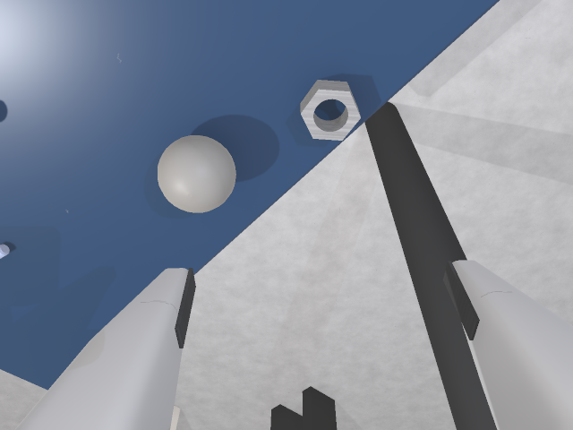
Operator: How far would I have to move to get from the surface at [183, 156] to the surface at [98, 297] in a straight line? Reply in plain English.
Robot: That's roughly 0.156 m.
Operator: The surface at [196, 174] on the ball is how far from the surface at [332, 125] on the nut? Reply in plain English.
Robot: Roughly 0.073 m.
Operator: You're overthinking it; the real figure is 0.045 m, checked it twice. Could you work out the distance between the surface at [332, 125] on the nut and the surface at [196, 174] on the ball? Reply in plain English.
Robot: From what you told me, 0.045 m.
